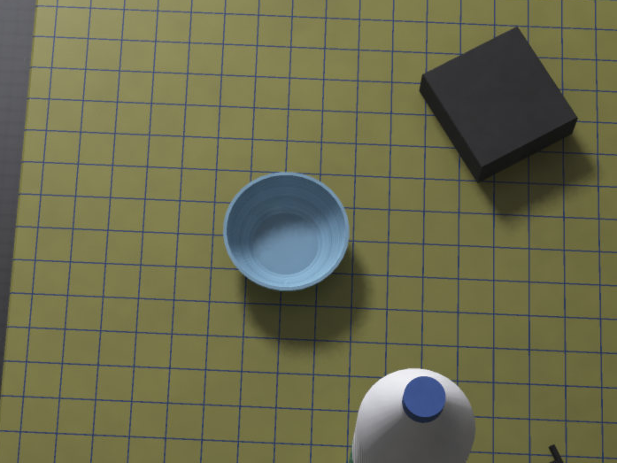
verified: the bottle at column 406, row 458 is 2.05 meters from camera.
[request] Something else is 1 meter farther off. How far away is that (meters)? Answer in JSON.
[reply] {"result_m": 3.05}
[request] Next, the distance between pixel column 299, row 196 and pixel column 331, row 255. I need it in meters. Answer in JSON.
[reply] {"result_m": 0.08}
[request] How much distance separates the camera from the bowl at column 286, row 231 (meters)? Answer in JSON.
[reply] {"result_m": 2.47}
